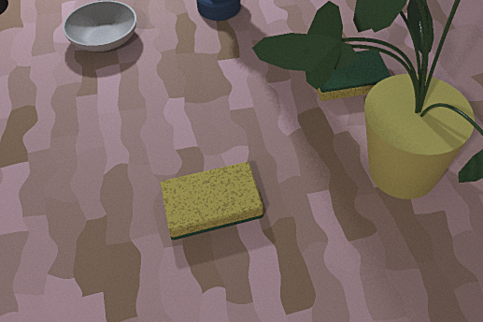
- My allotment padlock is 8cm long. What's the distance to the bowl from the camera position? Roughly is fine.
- 94cm
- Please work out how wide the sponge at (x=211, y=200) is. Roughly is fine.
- 8cm
